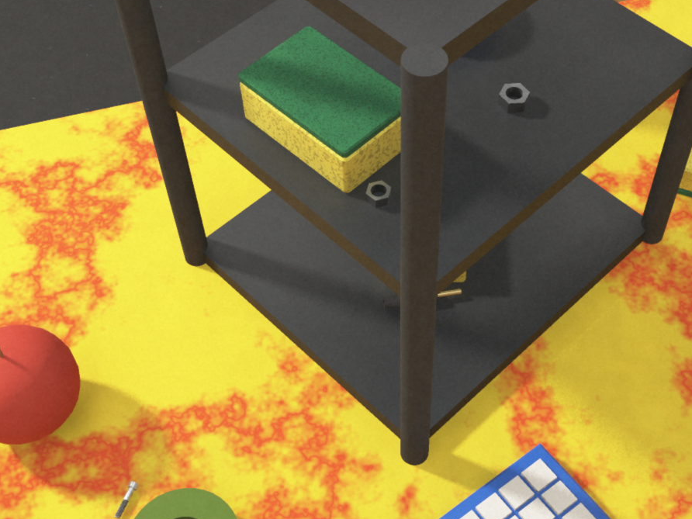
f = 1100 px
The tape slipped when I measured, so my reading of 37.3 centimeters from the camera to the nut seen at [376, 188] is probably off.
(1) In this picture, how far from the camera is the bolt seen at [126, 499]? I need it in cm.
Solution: roughly 70.7 centimeters
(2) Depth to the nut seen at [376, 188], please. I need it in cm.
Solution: roughly 61.4 centimeters
